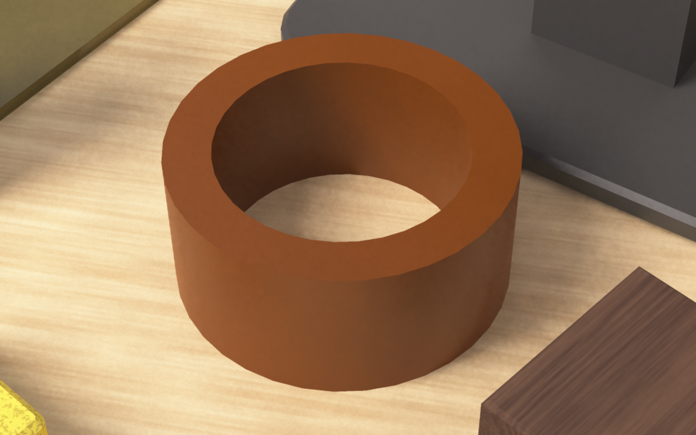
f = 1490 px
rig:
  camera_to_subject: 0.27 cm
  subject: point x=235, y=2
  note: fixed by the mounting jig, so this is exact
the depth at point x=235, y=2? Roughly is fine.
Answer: 0.27 cm can't be right. It looks like about 56 cm.
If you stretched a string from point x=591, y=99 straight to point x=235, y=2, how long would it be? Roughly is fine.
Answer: 14 cm.
